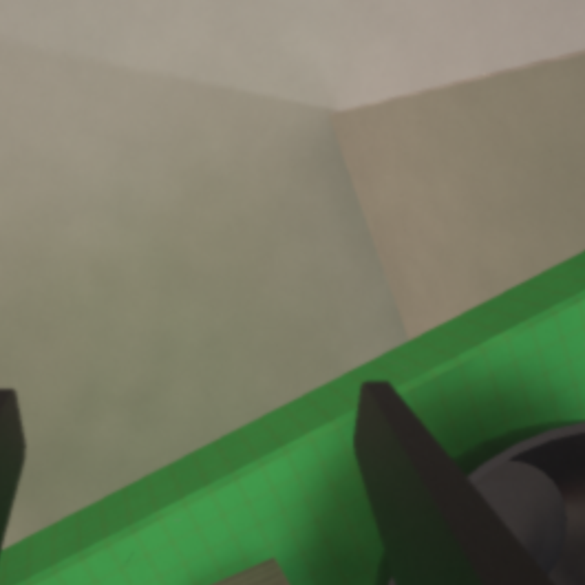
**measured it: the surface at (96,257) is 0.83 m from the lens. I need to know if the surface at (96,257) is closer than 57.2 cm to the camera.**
nope

